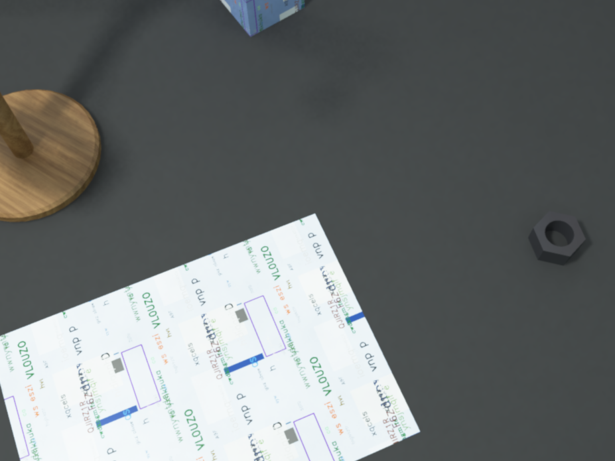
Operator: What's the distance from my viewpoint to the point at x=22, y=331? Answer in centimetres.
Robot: About 67.5 cm from the camera.
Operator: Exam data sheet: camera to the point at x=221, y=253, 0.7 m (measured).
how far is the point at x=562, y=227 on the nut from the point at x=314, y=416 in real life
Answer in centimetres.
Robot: It comes to 26.8 cm.
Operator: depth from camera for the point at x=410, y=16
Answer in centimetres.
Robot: The camera is 80.9 cm from the point at x=410, y=16.
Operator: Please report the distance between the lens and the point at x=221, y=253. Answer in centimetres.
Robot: 70 cm, going by the figure you gave.
